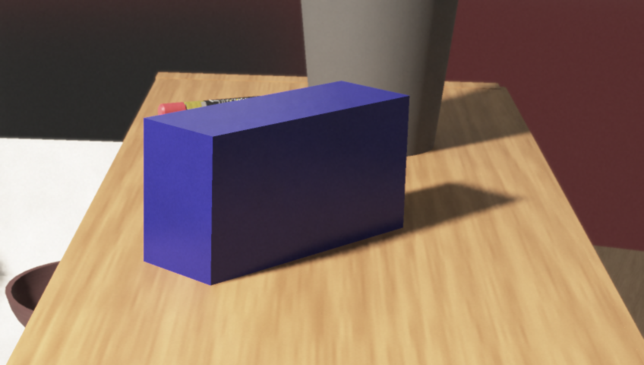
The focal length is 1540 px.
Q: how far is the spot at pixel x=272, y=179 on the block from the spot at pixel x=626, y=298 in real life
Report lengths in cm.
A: 414.7 cm
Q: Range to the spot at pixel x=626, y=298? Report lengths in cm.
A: 456.6 cm
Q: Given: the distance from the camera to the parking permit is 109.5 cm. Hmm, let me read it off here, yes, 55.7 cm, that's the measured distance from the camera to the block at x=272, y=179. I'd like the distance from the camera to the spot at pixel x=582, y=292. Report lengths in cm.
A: 55.1 cm
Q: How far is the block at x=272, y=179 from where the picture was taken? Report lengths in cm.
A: 55.7 cm
